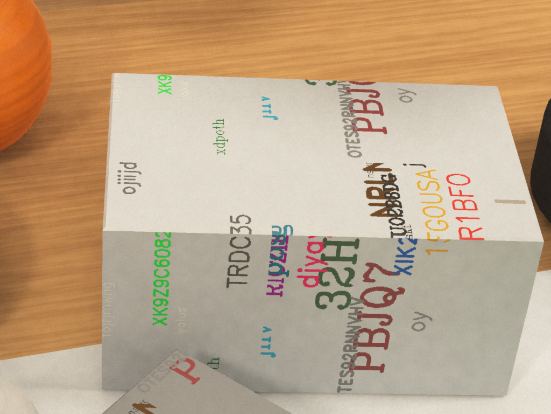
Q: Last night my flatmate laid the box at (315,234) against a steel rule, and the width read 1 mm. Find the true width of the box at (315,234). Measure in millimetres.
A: About 126 mm, going by the photo. Is 1 mm a typo?
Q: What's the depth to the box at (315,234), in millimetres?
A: 424 mm
